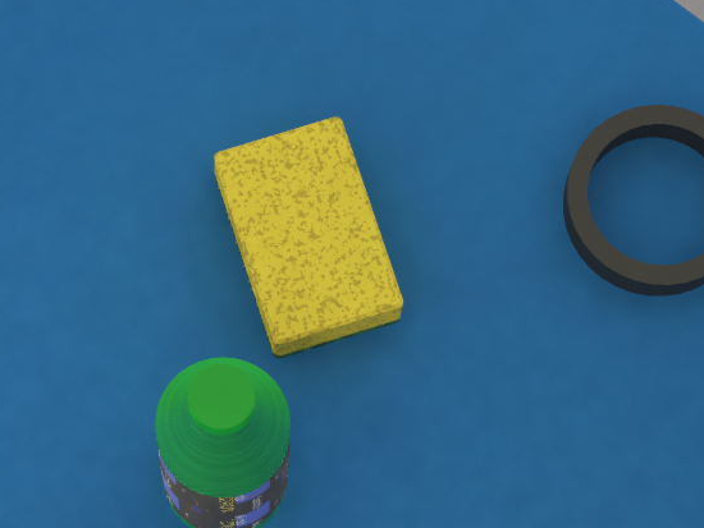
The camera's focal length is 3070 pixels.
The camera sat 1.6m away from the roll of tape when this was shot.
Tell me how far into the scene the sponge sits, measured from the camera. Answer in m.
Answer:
1.56
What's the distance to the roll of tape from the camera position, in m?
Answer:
1.6
